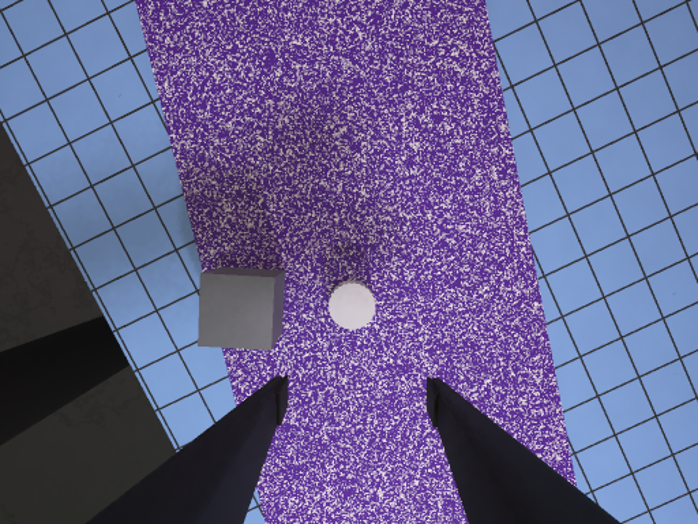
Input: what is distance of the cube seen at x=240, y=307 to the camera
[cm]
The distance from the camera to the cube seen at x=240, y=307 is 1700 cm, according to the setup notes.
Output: About 31.6 cm, going by the photo. Is 1700 cm a typo?
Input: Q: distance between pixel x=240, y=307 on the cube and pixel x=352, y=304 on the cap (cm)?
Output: Close to 9 cm.
